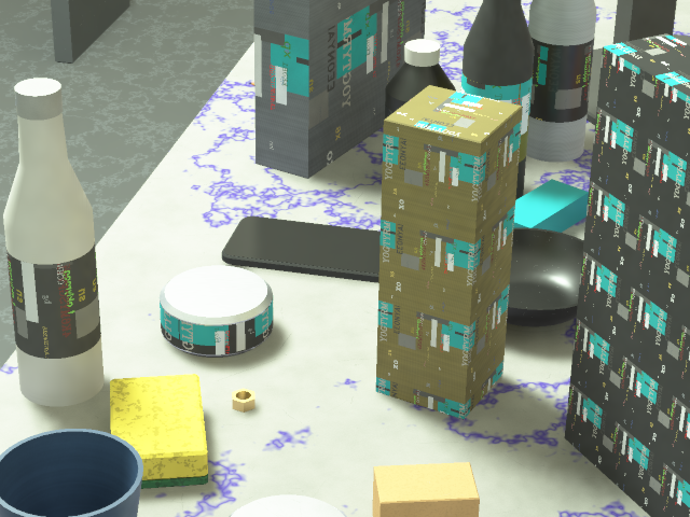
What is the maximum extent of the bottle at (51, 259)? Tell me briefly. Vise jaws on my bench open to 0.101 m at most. around 0.235 m
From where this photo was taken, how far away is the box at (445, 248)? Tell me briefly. I'd estimate 1.094 m.
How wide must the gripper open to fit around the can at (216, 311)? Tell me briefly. Probably around 0.083 m.
